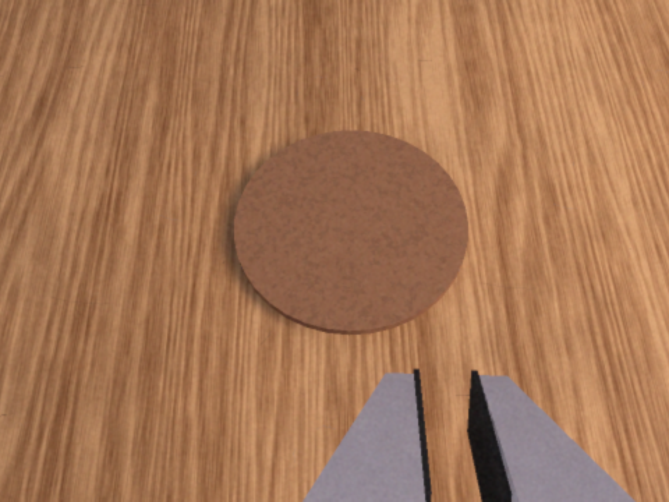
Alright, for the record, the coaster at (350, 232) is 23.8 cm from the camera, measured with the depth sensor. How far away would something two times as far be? 47.6 cm
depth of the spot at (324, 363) 21.8 cm
